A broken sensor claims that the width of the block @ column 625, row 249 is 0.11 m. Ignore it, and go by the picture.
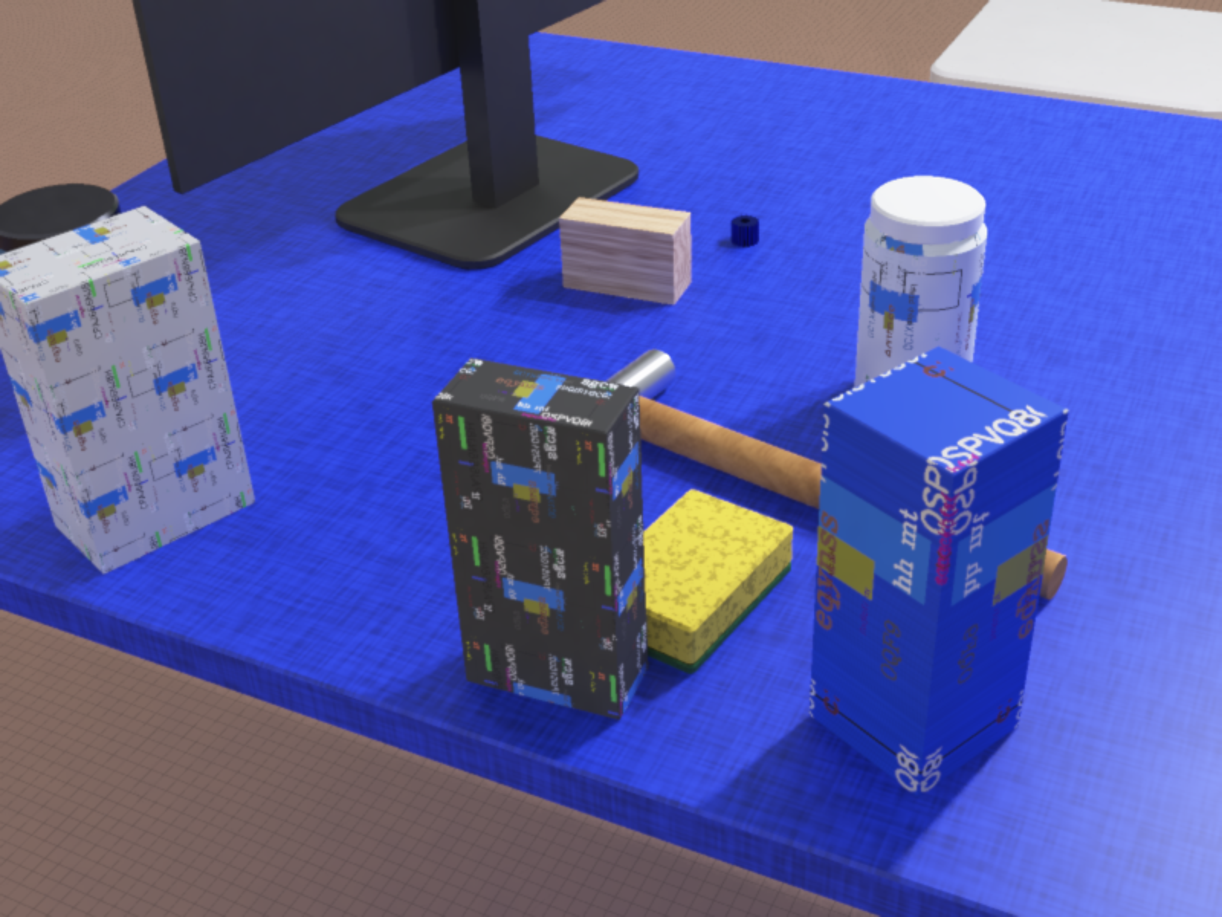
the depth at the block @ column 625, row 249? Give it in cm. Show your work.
Physical size ≈ 6.5 cm
Endpoints: (619, 295), (631, 206)
Apparent size = sqrt((631 - 619)^2 + (295 - 206)^2) = 90 px
Focal length ≈ 1510 px
Depth = focal length * physical size / apparent size = 1510 * 6.5 / 90 = 109.1 cm
